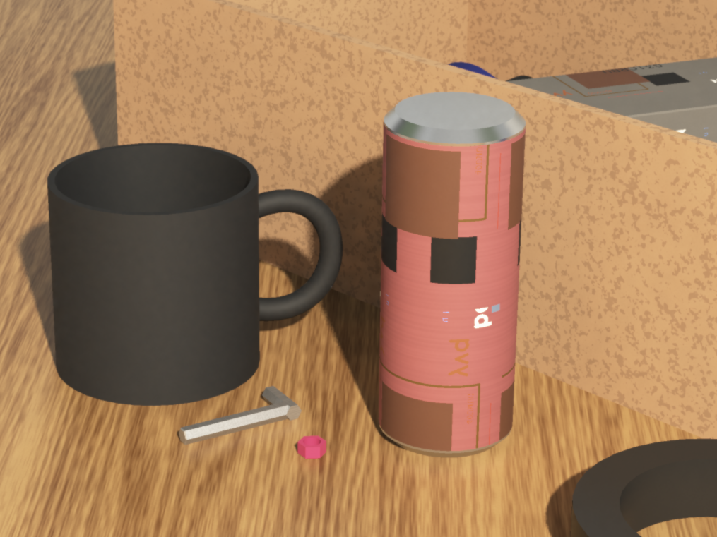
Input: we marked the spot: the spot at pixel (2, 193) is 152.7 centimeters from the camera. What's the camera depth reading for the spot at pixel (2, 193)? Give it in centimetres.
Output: 152.7 centimeters
